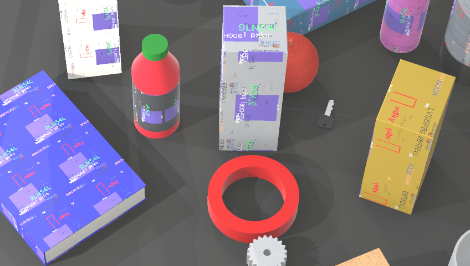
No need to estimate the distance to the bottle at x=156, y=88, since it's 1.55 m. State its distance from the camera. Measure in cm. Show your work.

Distance from the camera = 155.0 cm (from the question)
No estimate is needed, so the answer is 155.0 cm.
